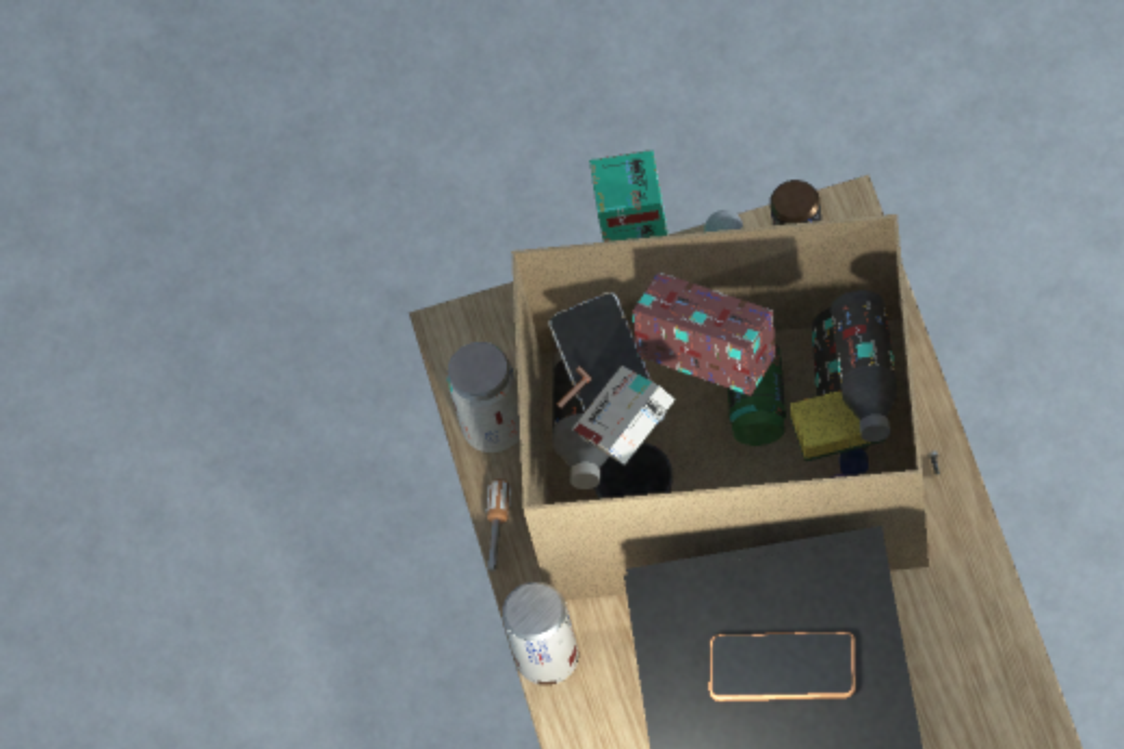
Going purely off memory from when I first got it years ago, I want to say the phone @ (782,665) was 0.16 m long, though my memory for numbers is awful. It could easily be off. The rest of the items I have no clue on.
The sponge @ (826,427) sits 3.99 m from the camera.
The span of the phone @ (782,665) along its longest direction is 0.14 m.
